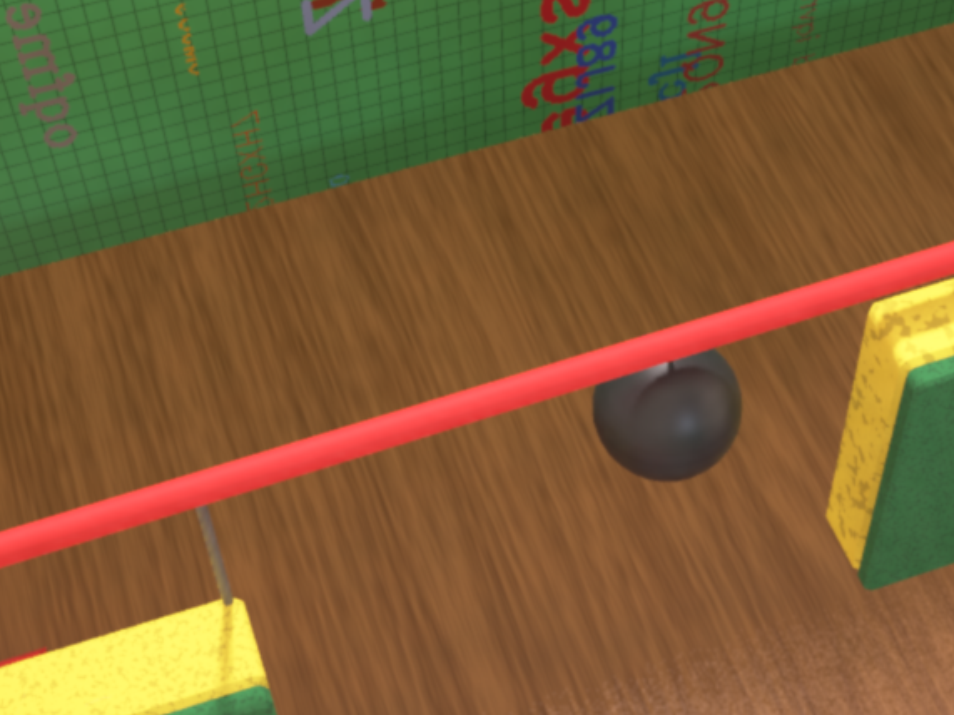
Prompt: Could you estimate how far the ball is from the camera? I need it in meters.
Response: 0.432

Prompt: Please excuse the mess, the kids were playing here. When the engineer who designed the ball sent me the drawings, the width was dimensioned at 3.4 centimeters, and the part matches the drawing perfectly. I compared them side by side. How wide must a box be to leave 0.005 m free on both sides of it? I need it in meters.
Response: 0.044

